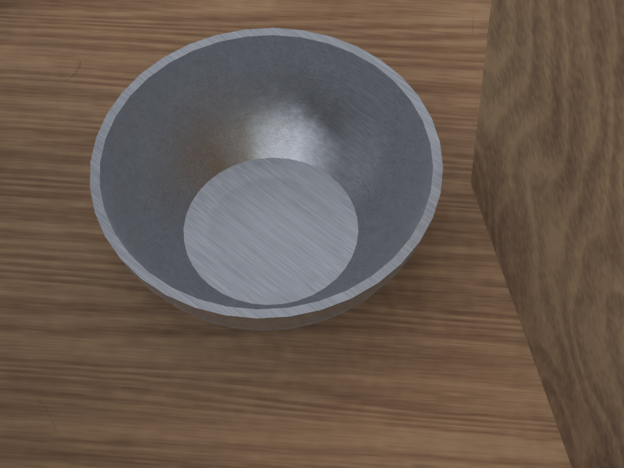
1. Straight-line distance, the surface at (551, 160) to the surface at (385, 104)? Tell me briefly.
Approximately 9.7 cm.
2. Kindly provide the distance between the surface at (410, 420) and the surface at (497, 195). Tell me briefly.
Just about 7.5 cm.
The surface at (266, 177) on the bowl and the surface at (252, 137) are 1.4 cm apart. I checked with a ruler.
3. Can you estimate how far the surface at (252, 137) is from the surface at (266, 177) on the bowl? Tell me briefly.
1.4 cm
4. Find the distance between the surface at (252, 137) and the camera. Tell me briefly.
The depth is 51.7 cm.
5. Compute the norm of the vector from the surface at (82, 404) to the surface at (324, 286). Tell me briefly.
I get 8.1 cm.
